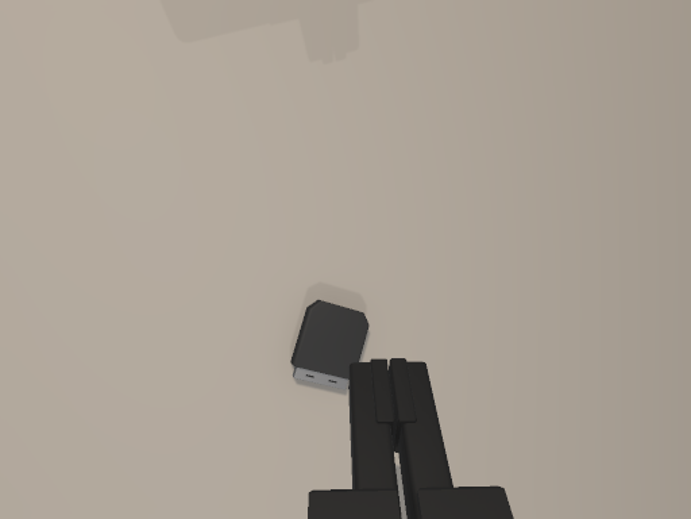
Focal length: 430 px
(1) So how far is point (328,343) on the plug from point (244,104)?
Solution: Approximately 0.14m.
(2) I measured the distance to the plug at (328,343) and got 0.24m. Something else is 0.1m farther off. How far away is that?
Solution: 0.34m.
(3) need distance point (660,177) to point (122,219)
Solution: Approximately 0.368m.
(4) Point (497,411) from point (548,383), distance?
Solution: Approximately 0.043m.
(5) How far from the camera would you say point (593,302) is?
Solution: Approximately 0.304m.
